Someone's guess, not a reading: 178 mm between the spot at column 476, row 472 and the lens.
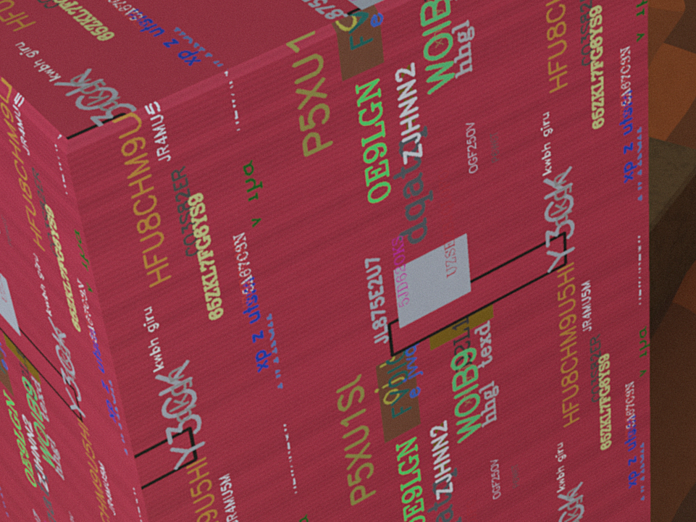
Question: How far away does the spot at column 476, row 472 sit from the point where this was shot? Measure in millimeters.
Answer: approximately 250 mm

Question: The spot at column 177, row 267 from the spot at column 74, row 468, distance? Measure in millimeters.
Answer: approximately 43 mm

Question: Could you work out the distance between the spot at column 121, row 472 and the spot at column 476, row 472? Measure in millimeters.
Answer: approximately 49 mm

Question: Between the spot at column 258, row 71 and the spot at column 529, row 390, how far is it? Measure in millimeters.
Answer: approximately 67 mm

